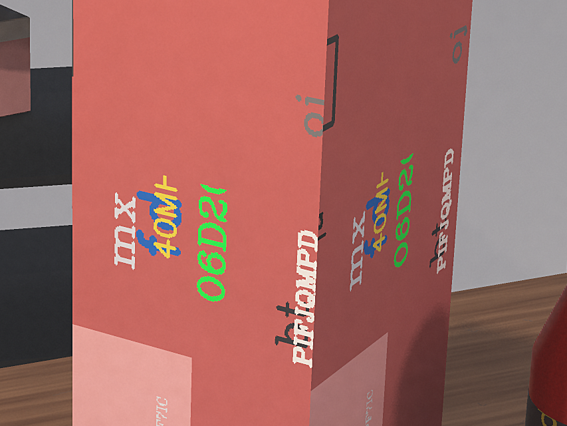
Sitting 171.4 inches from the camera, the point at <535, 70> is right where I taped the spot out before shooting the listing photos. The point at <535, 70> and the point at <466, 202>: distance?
Roughly 33.8 inches.
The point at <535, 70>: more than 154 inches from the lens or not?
Yes.
